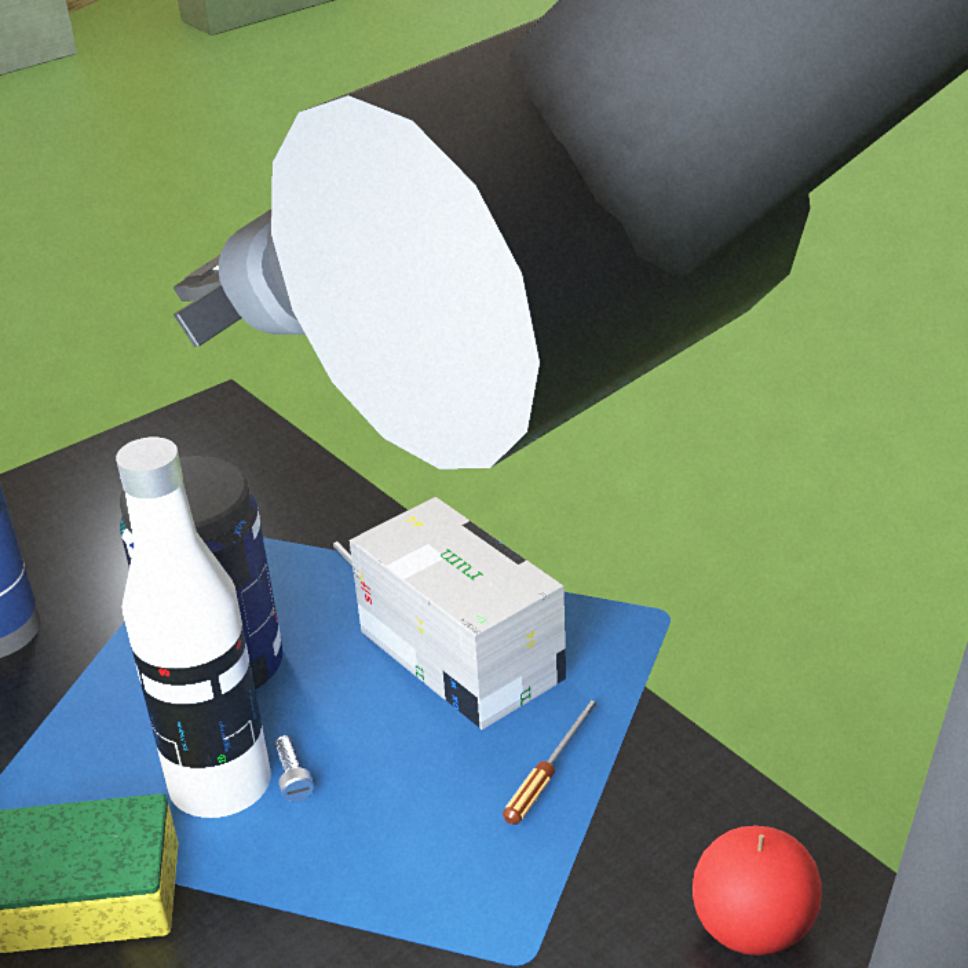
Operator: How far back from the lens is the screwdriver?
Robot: ~92.2 centimetres
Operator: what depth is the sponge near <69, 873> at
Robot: ~83.4 centimetres
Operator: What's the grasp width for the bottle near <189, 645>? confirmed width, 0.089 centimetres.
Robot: 0.089 centimetres can't be right. It looks like about 5.8 centimetres.
